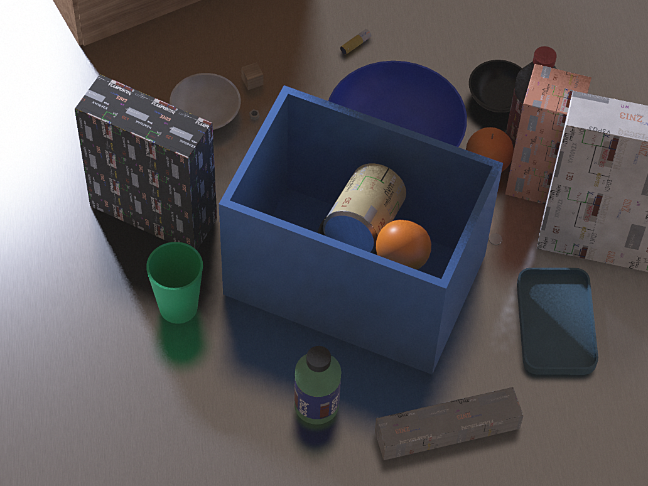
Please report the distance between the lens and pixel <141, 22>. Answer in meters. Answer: Approximately 2.59 m.
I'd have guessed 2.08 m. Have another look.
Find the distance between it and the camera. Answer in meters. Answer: 2.59 m, roughly.
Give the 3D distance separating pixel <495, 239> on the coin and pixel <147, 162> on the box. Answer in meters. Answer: Somewhere around 0.5 m.
